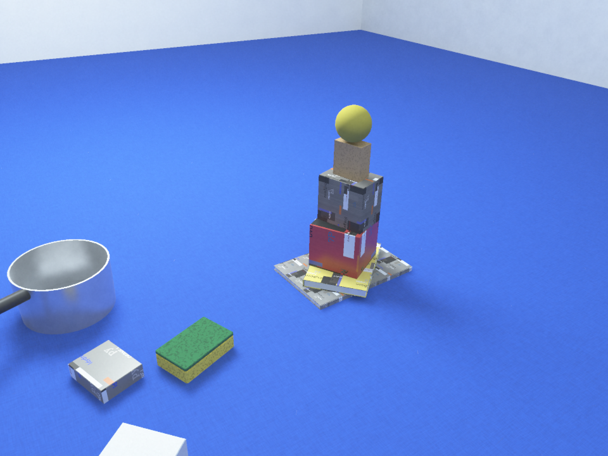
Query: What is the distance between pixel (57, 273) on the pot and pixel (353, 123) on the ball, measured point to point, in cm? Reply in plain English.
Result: The straight-line distance between pixel (57, 273) on the pot and pixel (353, 123) on the ball is 64.5 cm.
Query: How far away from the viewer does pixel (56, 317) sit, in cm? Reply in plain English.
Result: The range from the camera to pixel (56, 317) is 91.9 cm.
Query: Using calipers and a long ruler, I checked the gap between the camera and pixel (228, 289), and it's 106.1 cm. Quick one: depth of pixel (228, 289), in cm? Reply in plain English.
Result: The distance from the camera to pixel (228, 289) is 106.1 cm.
